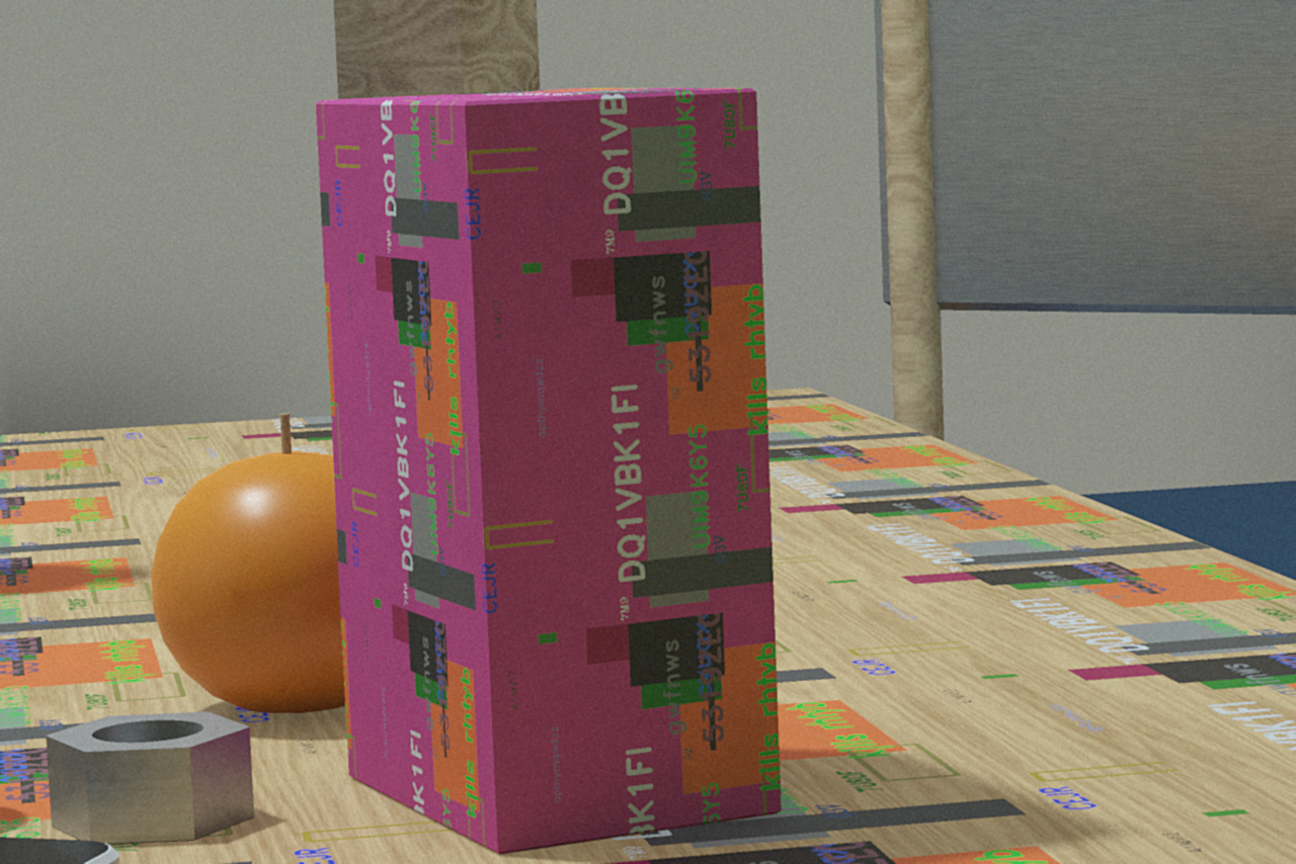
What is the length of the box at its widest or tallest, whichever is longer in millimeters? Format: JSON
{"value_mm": 157}

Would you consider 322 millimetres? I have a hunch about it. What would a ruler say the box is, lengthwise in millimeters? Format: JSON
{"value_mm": 157}

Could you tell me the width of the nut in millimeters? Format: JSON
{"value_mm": 44}

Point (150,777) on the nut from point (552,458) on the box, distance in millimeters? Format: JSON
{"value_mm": 113}

